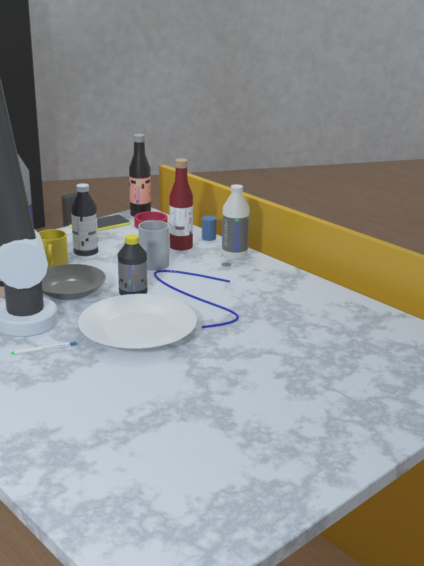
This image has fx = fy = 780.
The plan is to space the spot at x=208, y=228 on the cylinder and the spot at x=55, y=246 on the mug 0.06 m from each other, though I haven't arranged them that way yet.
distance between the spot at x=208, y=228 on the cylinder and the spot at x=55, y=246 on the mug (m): 0.42
